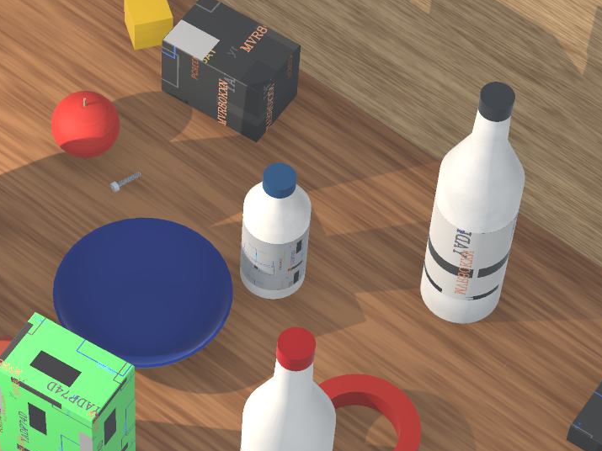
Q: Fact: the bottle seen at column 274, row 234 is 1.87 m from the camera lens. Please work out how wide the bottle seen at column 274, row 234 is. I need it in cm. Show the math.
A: Distance from the camera: about 187.0 cm (as stated)
Edges: (242, 228), (308, 233)
Size in the image = sqrt((308 - 242)^2 + (233 - 228)^2) = 66 px
Focal length: about 2370 px
Real size = distance from the camera * size in the image / focal length = 187.0 * 66 / 2370 = 5.2 cm
